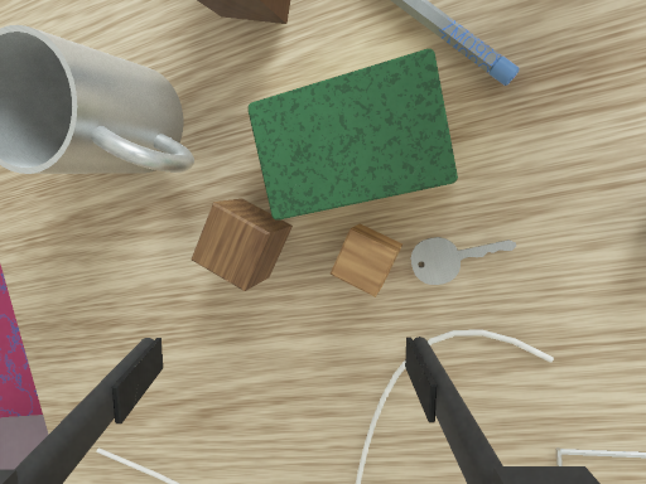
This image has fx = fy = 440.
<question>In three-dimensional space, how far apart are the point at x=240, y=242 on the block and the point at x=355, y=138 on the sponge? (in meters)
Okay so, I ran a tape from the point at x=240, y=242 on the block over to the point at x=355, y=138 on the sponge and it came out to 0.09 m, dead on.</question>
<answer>0.09 m</answer>
